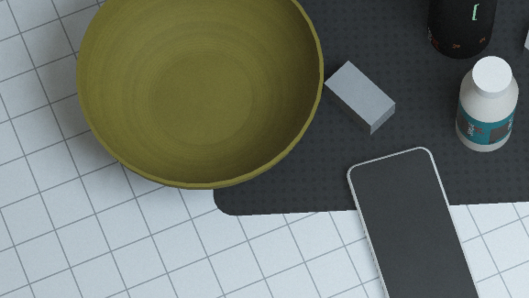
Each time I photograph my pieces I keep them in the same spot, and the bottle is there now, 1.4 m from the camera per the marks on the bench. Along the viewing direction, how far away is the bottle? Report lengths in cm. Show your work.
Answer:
Distance = 140.0 cm (given)
No estimate is needed, so the answer is 140.0 cm.
